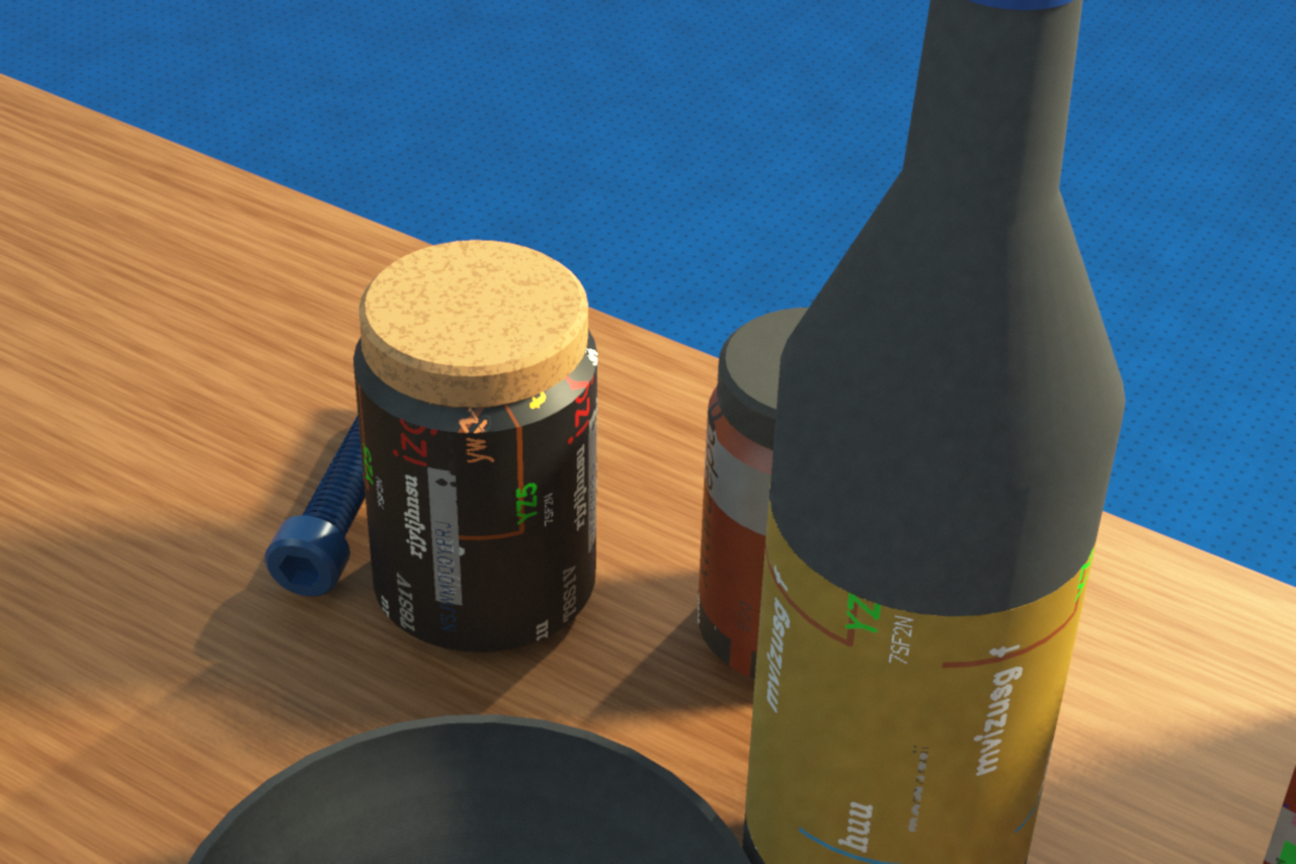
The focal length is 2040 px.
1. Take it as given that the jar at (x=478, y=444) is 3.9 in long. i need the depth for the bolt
about 20.1 in
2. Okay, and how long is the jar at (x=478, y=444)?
3.9 in
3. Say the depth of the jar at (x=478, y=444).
about 17.9 in
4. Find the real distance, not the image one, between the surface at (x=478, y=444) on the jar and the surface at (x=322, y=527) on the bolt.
about 2.9 in
